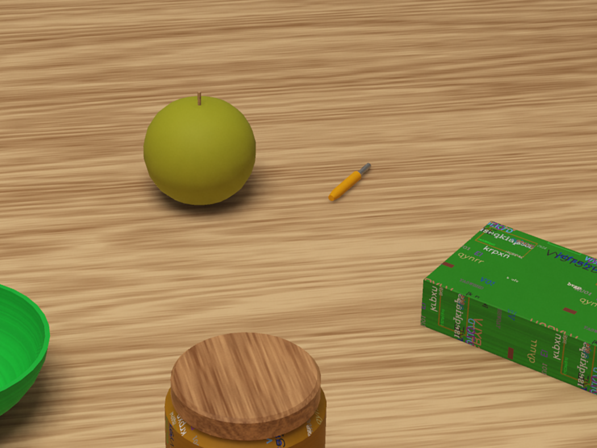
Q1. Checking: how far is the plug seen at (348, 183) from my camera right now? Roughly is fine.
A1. 139 cm.

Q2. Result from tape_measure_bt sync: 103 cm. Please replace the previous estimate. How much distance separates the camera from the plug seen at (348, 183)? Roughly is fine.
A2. 103 cm.

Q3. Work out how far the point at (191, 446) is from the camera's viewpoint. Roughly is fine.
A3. 76 cm.

